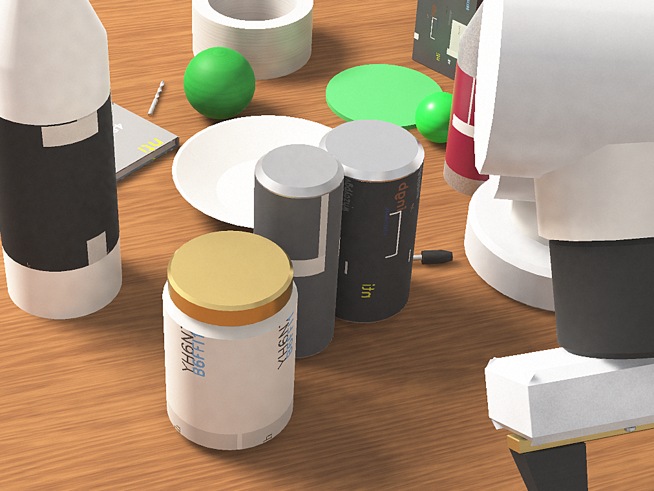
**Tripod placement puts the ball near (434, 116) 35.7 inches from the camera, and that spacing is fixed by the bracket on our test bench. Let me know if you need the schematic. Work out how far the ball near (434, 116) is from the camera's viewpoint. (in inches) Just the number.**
35.7

